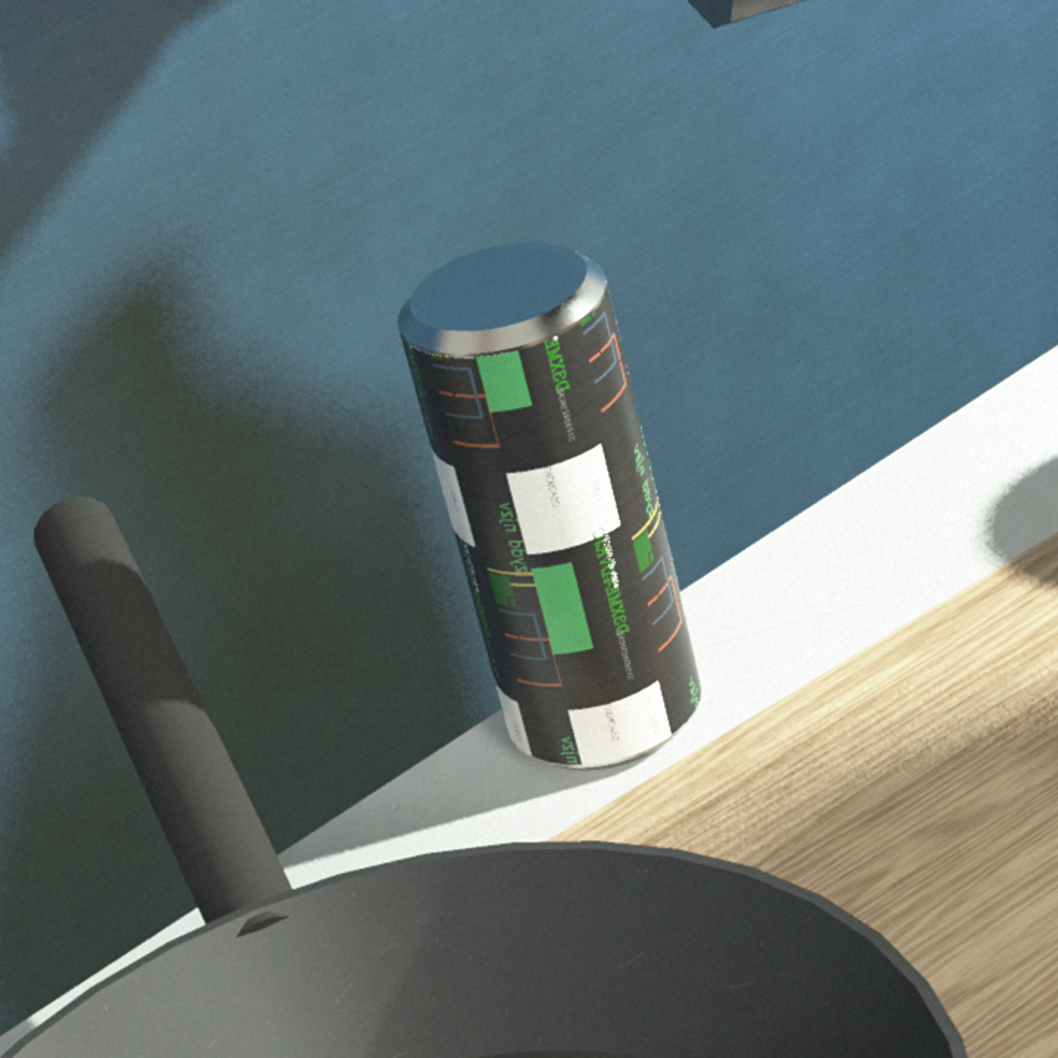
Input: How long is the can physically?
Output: 140 mm
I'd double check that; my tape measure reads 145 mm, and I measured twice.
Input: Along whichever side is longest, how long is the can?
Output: 145 mm
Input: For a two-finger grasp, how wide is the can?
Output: 54 mm
